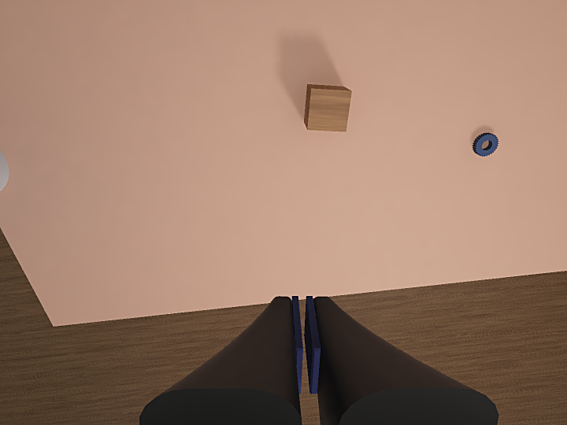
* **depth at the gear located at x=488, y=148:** 0.429 m
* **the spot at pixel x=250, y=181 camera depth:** 0.442 m
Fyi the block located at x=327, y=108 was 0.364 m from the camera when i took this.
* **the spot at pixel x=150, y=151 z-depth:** 0.42 m
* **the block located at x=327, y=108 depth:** 0.364 m
